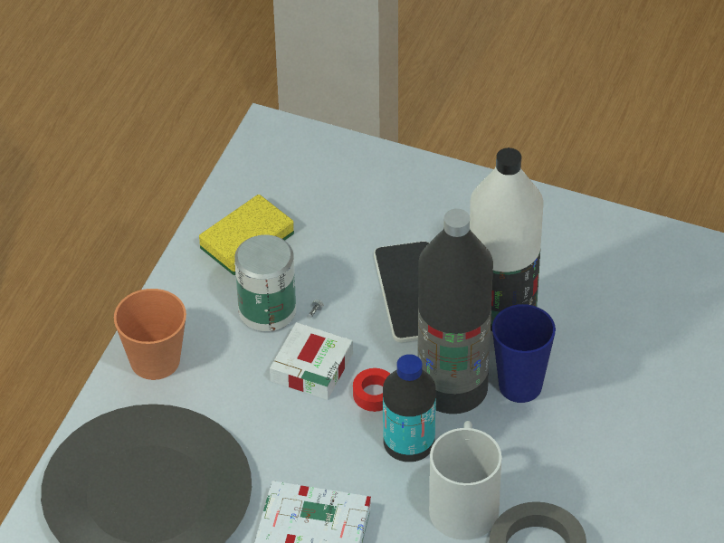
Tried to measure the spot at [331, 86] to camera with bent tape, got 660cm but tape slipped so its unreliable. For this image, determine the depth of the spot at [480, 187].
302cm
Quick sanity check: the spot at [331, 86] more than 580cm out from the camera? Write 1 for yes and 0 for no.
0
